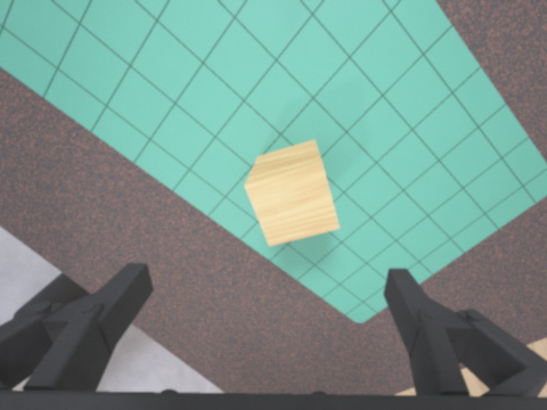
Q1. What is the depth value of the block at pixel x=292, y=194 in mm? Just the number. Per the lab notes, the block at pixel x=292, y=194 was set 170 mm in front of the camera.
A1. 170

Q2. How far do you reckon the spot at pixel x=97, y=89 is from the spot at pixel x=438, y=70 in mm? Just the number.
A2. 258

